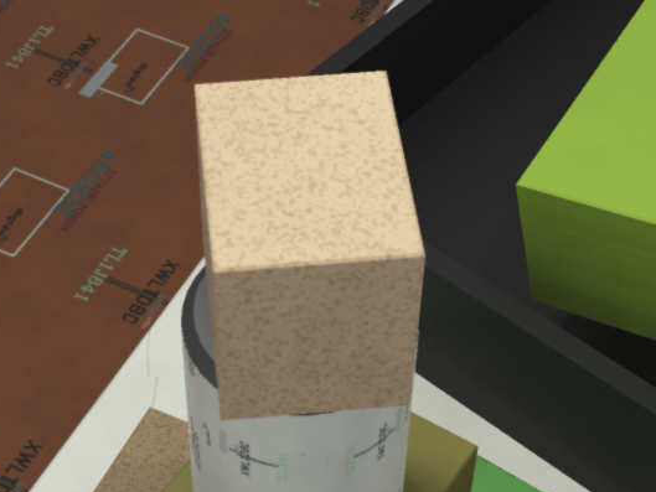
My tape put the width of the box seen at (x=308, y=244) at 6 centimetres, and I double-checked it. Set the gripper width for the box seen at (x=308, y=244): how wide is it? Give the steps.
Actual size ≈ 6.0 cm (given)
There's nothing to calculate: the width is 6.0 cm.
